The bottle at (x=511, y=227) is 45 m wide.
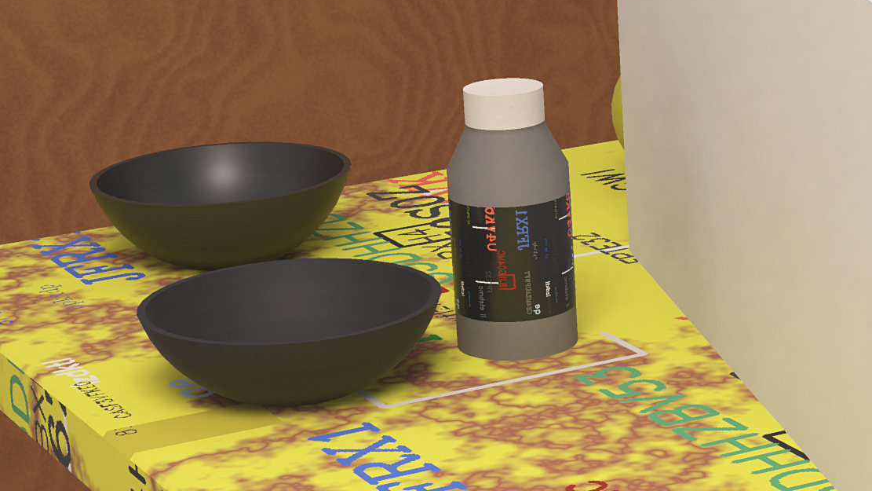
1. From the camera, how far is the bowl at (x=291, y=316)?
About 1169 mm.
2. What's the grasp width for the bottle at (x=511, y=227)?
It looks closer to 45 mm, so I'd double-check that 45 m.
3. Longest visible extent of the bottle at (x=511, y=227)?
I'd say 105 mm.
